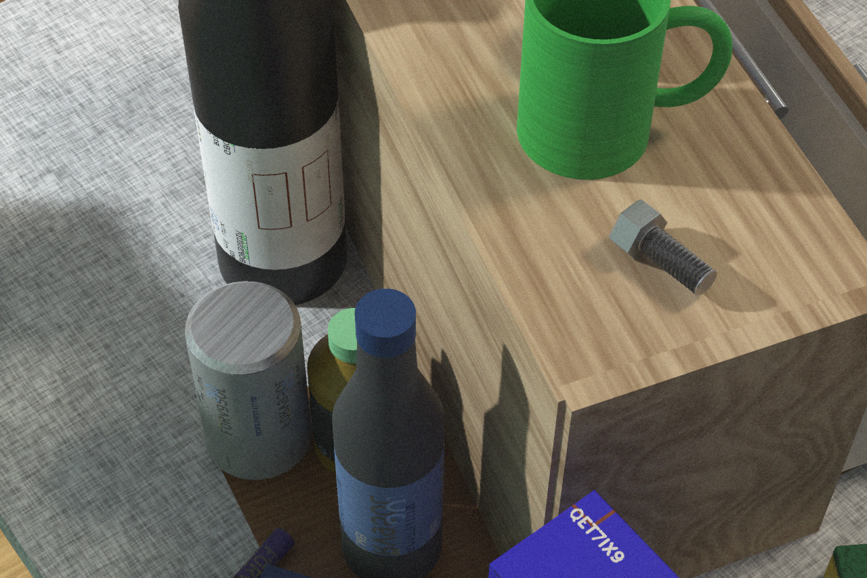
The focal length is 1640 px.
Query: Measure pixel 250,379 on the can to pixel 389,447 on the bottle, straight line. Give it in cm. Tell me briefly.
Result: The distance is about 11.1 centimeters.
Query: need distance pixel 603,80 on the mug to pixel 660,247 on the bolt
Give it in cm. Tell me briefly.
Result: Around 8.6 centimeters, point to point.
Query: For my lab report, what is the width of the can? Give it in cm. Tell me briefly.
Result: About 6.4 centimeters across.
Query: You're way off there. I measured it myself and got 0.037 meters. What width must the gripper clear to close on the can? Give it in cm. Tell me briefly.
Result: The stated value is 3.7 centimeters.
